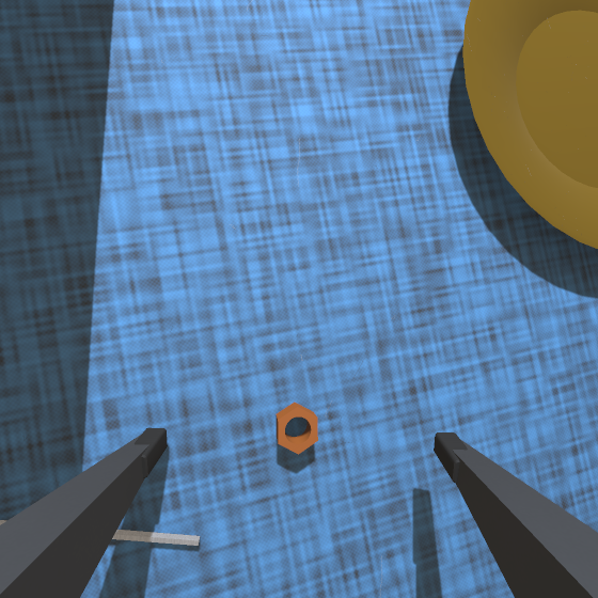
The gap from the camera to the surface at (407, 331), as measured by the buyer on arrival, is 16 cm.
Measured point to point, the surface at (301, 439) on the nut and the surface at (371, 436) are 3.5 cm apart.
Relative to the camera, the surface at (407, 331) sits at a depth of 16 cm.
